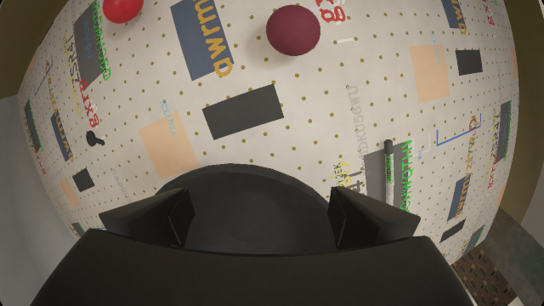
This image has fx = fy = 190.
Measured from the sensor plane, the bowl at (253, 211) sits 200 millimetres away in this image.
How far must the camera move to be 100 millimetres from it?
100 millimetres
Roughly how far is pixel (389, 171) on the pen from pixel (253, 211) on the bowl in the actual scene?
Approximately 152 millimetres
